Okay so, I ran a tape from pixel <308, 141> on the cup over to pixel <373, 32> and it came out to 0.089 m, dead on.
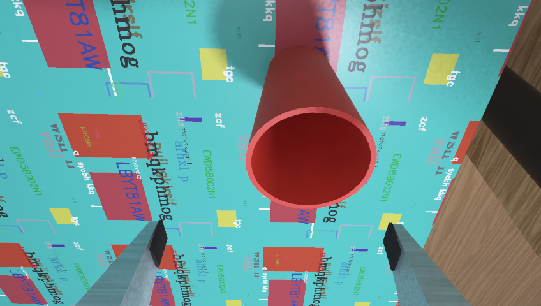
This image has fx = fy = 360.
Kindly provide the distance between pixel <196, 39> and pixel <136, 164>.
0.133 m
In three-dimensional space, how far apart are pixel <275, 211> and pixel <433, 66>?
0.194 m
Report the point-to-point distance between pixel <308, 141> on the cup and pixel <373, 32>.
From what you told me, 0.089 m.
